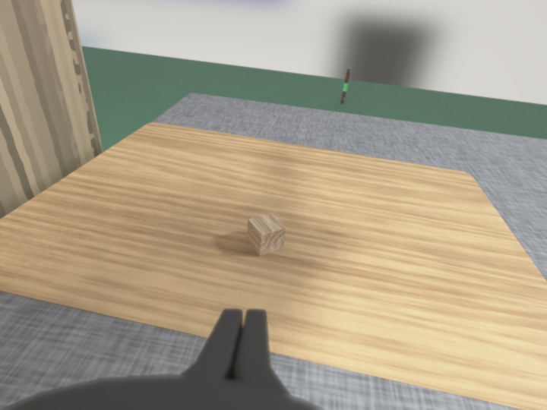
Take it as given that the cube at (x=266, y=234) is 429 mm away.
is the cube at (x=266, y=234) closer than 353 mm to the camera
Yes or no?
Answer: No
